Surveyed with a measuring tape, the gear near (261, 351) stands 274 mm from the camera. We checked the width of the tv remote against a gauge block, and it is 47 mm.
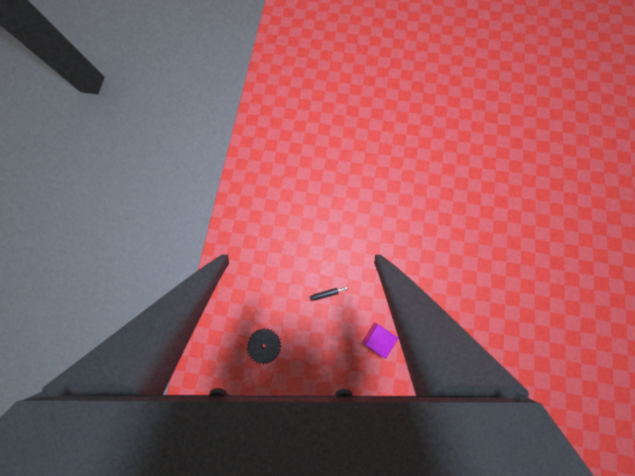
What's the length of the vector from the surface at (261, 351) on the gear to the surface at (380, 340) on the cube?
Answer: around 115 mm
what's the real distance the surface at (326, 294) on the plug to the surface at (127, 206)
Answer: around 891 mm
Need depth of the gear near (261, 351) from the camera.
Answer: 274 mm
